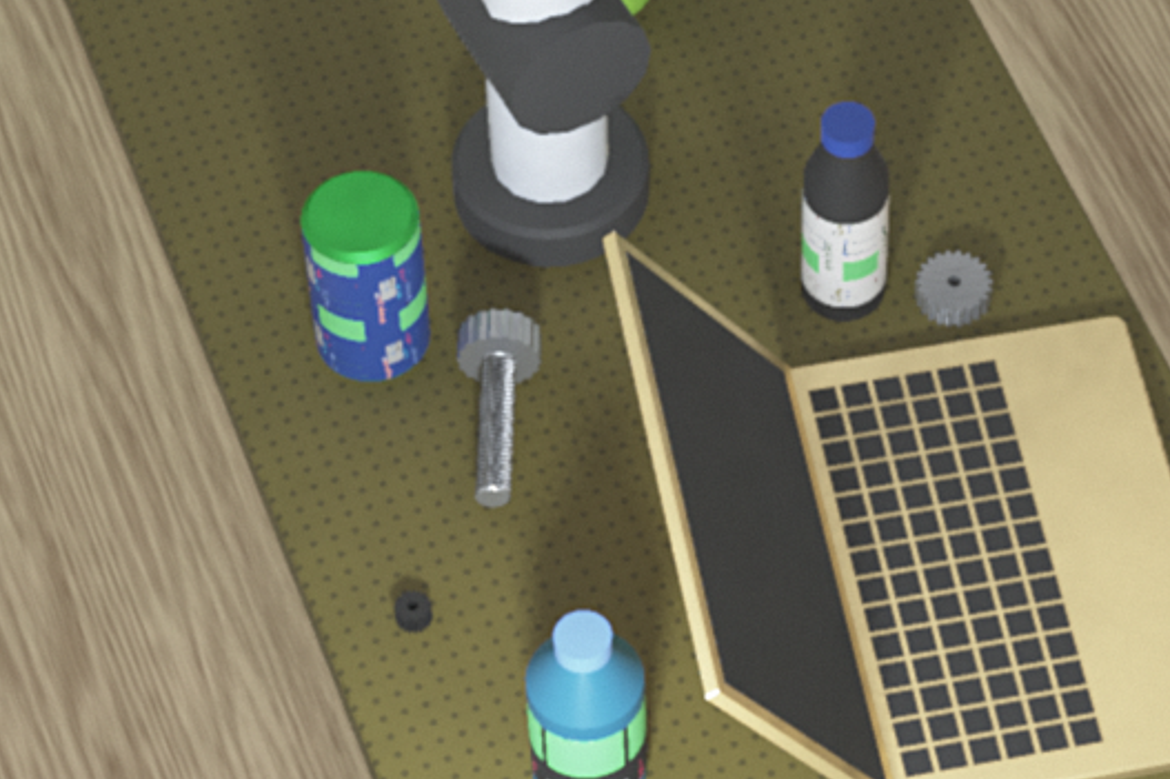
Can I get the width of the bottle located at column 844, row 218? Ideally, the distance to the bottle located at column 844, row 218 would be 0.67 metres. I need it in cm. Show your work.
Depth ≈ 262.4 cm
Endpoints: (805, 210), (887, 213)
Apparent size = √((887 - 805)² + (213 - 210)²) = 82 px
Focal length ≈ 4580 px
Actual size = depth · apparent size / focal length = 262.4 · 82 / 4580 = 4.7 cm
